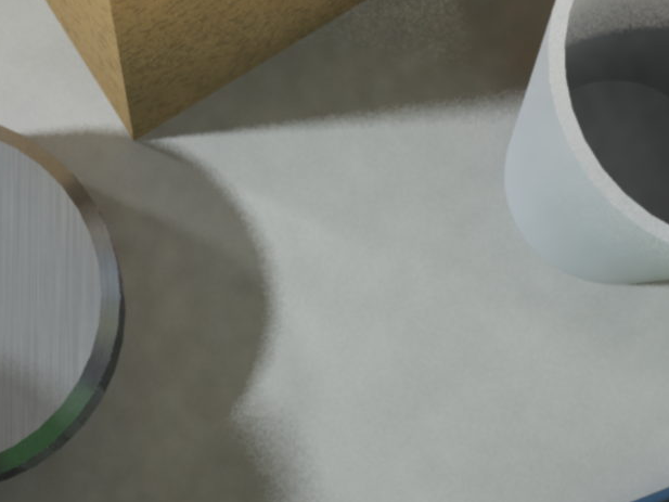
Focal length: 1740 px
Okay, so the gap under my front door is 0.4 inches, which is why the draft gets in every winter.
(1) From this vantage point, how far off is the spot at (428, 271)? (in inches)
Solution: About 16.8 inches.
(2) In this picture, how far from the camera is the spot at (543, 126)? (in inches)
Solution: 13.4 inches, roughly.
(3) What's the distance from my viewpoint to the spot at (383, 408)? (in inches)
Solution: Estimated at 16.5 inches.
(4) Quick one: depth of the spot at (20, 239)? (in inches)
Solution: That's 15.1 inches.
